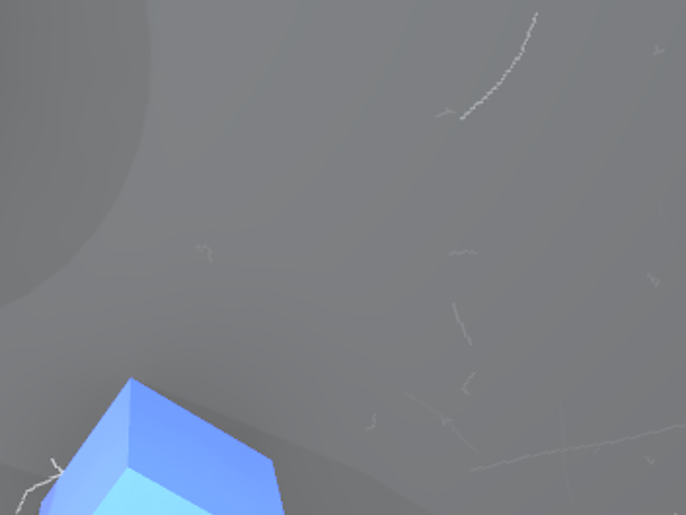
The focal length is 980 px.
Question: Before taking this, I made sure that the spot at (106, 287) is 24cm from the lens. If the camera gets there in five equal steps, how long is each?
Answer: 4.8cm

